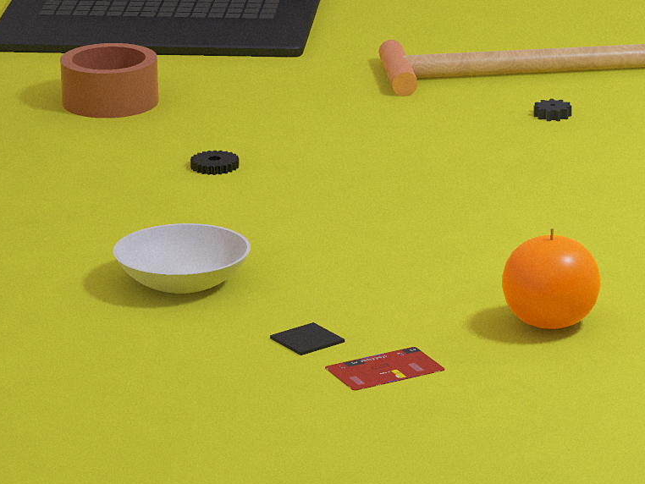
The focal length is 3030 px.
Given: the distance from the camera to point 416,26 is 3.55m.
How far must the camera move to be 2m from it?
1.55m.
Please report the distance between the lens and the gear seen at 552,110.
3.24m.
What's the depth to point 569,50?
3.38m.
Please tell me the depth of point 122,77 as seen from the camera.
3.25m.
